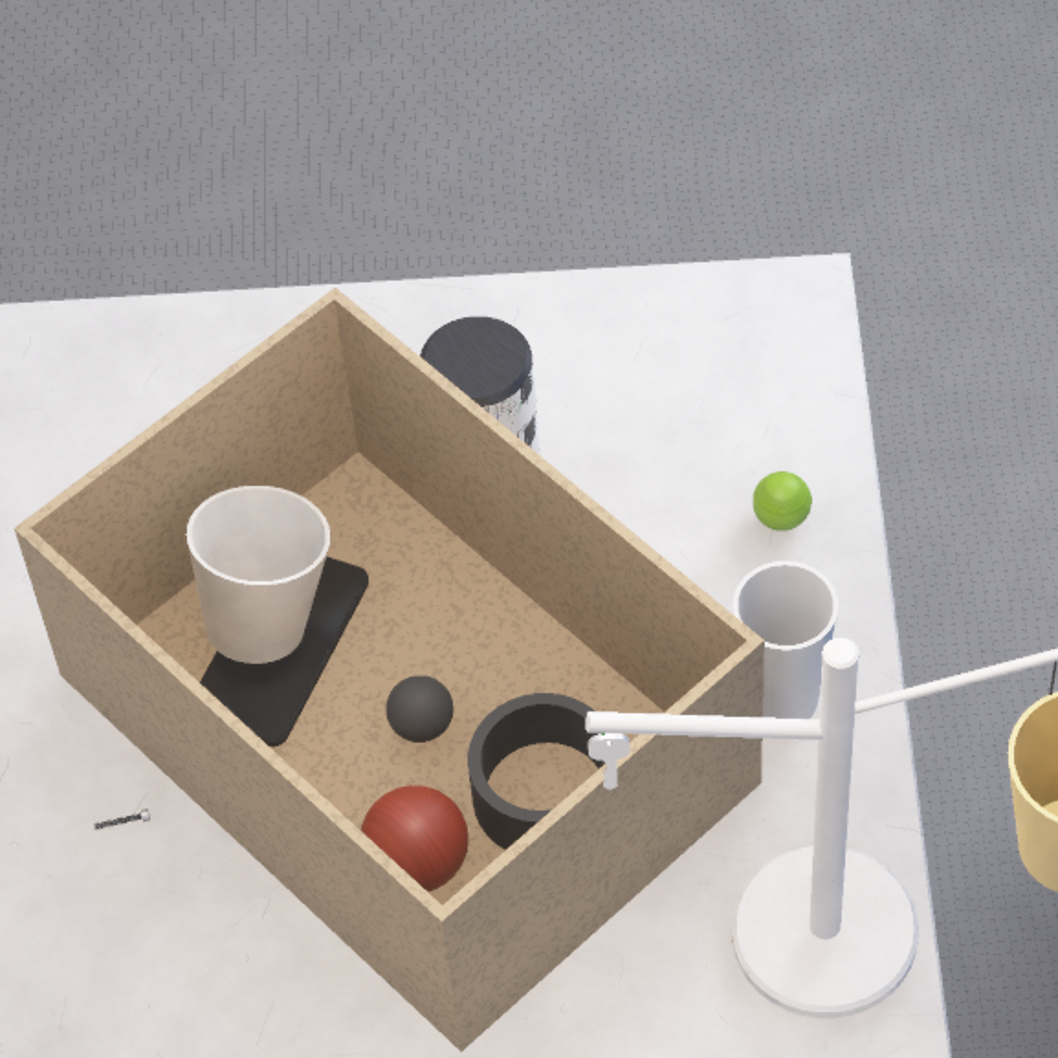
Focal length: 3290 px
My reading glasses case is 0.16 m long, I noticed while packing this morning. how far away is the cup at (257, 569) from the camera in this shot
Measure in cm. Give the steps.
Real span ≈ 7.7 cm
Edge pixels: (195, 574), (319, 574)
Span in the image = 319 - 195 = 124 px
Distance from the camera = focal length · real span / span in the image = 3290 · 7.7 / 124 = 204.3 cm
